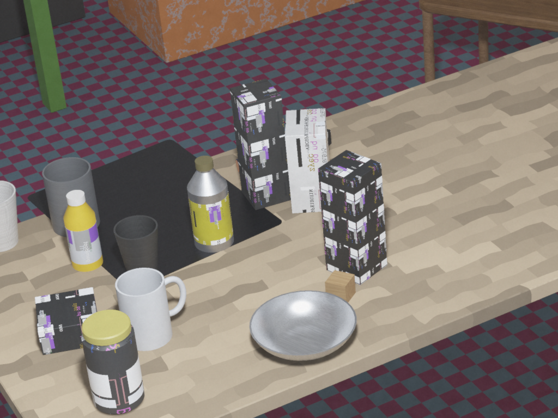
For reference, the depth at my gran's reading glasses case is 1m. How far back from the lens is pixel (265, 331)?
I'd estimate 2.48m.

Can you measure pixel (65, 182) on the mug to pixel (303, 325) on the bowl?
Looks like 0.51m.

